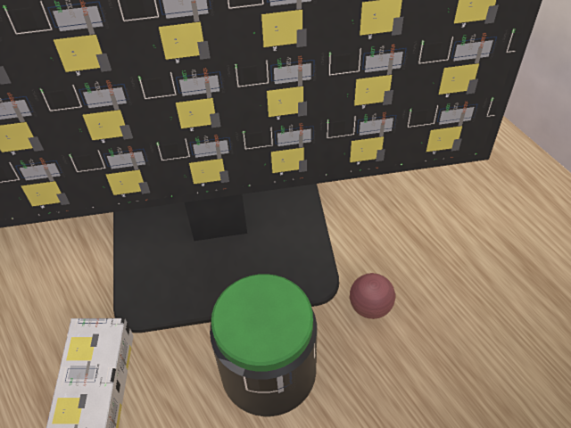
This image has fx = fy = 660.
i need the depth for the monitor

53.3 cm or so.

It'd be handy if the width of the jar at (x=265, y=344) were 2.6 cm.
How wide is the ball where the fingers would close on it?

The ball: about 4.1 cm.

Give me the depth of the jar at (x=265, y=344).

49.3 cm.

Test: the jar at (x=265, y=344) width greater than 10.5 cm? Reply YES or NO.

NO

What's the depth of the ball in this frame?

I'd estimate 59.2 cm.

